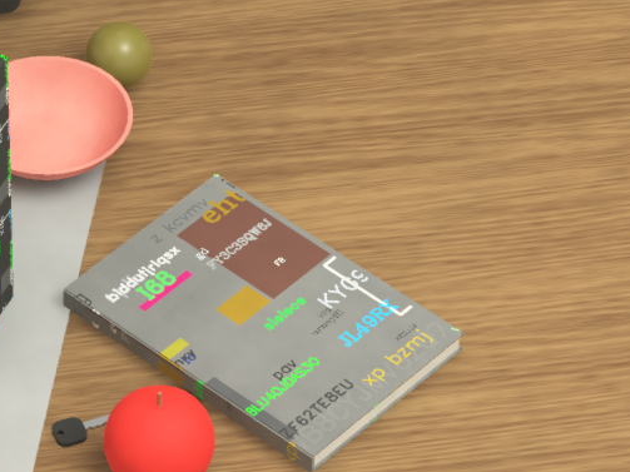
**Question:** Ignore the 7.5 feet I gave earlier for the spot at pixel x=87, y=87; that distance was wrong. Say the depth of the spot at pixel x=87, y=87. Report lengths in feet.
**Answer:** 9.4 feet

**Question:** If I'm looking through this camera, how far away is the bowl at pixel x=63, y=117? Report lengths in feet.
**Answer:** 9.4 feet

